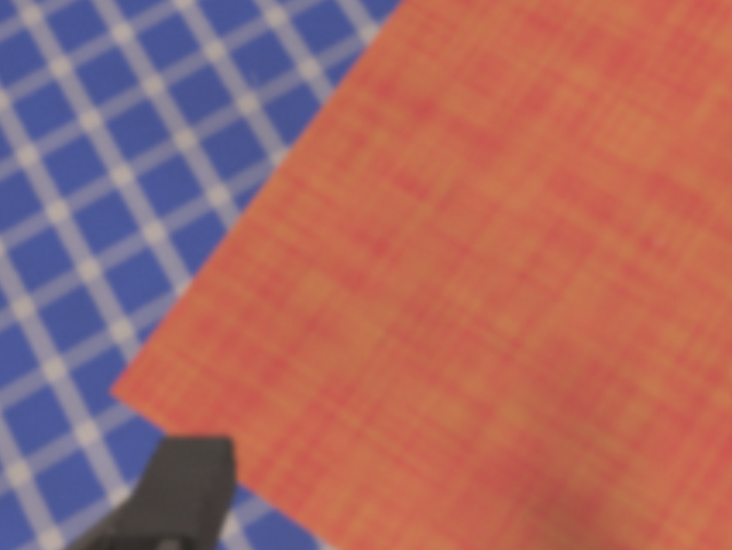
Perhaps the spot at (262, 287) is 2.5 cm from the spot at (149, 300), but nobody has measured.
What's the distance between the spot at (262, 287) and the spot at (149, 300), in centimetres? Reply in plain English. Straight-line distance, the spot at (262, 287) to the spot at (149, 300): 3.2 cm.
